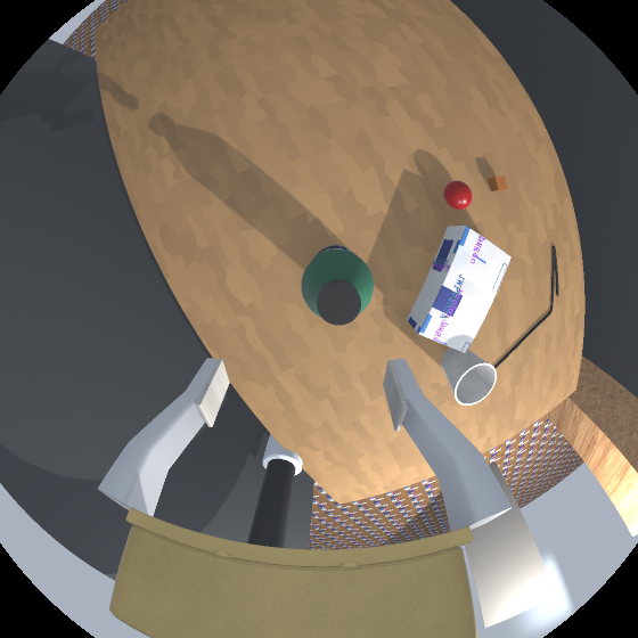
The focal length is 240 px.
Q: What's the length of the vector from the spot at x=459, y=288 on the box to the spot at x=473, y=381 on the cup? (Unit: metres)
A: 0.172 meters.
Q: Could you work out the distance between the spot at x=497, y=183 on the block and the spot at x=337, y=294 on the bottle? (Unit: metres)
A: 0.331 meters.
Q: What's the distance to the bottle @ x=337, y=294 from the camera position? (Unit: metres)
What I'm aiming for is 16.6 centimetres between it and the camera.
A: 0.16 meters.
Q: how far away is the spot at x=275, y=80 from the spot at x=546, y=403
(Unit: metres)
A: 0.908 meters.
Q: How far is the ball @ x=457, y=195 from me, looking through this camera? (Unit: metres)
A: 0.255 meters.
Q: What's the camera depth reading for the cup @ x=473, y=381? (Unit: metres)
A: 0.34 meters.
